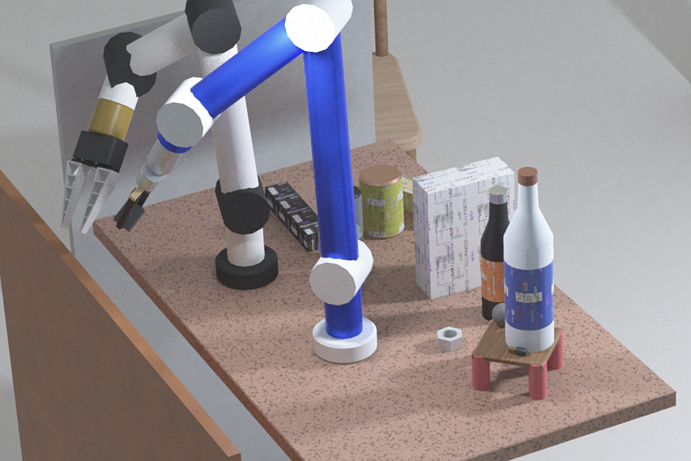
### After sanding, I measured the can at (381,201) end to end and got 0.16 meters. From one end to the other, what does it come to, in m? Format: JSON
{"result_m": 0.16}

